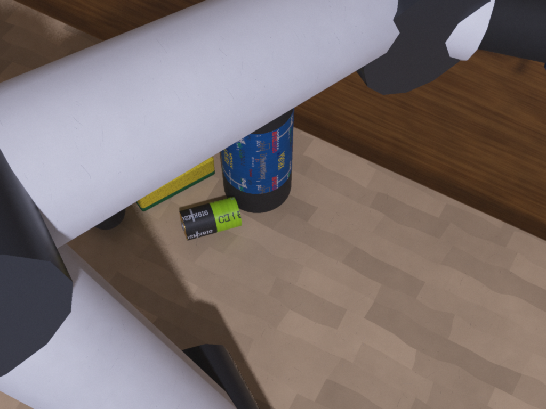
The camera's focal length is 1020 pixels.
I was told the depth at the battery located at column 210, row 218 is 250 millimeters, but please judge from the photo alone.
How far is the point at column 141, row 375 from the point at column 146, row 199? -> 519 millimeters
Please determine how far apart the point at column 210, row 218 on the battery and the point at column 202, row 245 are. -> 36 millimeters
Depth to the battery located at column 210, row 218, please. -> 1083 millimeters
